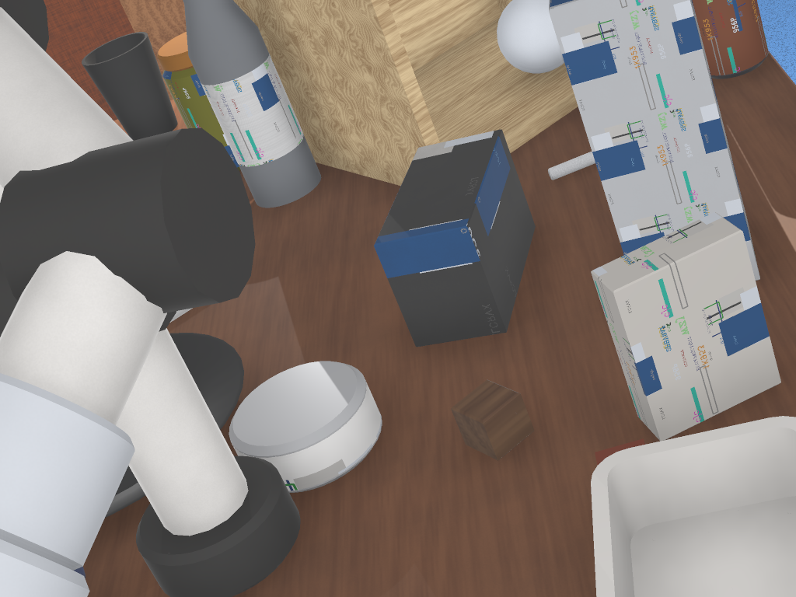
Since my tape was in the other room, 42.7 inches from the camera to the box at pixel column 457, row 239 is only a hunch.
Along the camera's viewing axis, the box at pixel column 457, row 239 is 30.7 inches out.
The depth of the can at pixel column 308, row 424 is 28.9 inches.
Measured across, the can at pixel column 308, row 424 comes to 3.1 inches.
